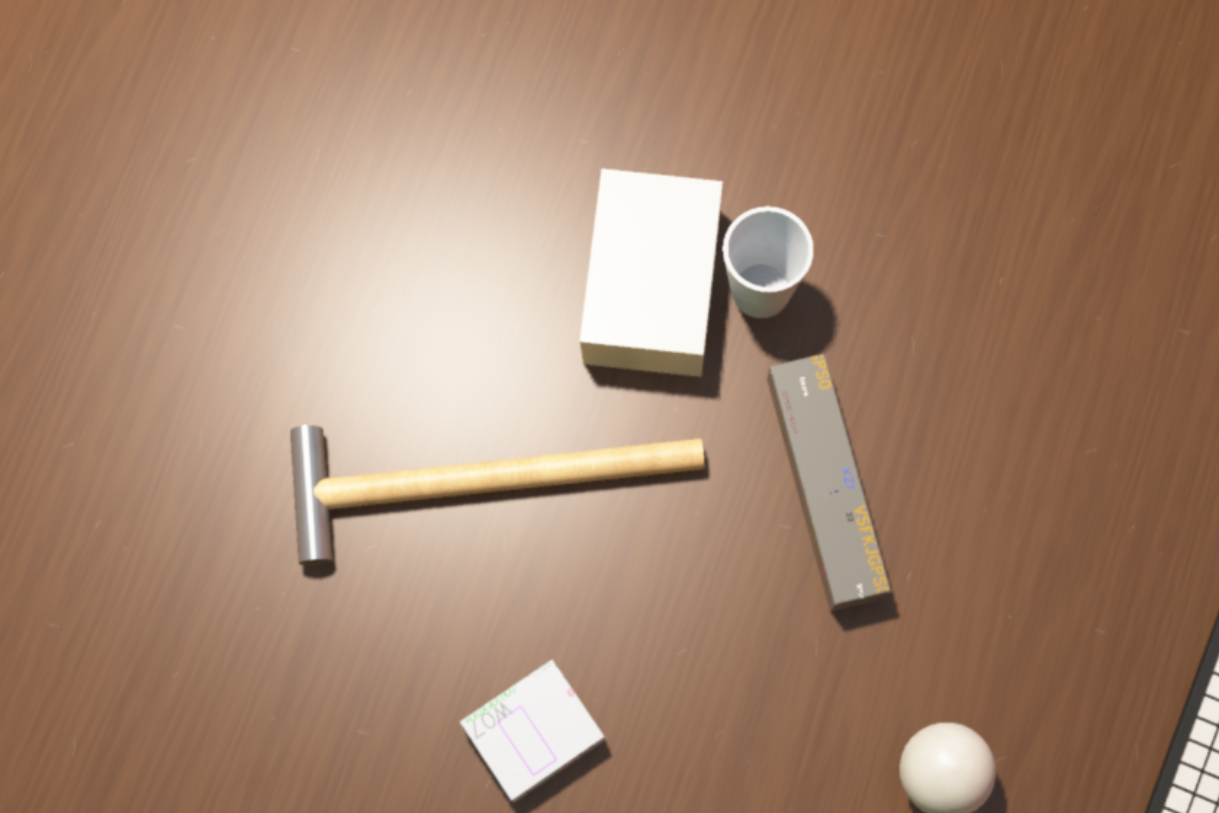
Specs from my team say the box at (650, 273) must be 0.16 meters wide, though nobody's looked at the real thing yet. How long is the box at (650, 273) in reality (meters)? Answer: Roughly 0.16 meters
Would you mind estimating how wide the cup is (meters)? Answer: Roughly 0.07 meters
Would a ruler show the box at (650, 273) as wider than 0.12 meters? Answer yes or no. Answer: No
